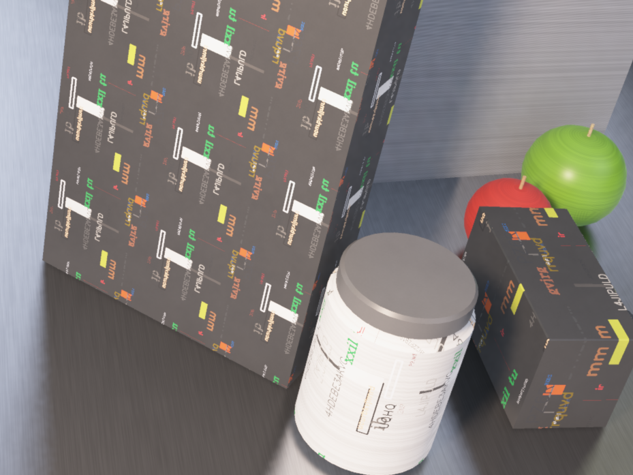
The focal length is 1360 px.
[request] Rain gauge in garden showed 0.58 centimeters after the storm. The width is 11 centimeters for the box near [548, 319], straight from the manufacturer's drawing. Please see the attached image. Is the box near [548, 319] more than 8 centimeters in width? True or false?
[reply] true
